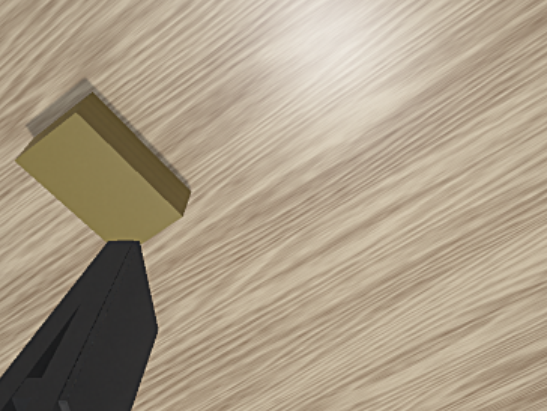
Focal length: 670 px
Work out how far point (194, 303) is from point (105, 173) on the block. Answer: It's about 82 mm.
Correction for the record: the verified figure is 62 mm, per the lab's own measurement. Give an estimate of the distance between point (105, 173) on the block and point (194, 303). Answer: I'll go with the given 62 mm.
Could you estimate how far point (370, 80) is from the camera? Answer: The depth is 183 mm.
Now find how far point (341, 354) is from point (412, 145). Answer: Straight line: 87 mm.
